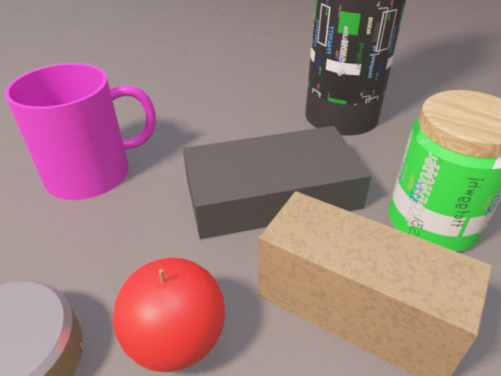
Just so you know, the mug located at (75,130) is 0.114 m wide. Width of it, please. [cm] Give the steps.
Actual size = 11.4 cm (from the question)
So the width is 11.4 cm.
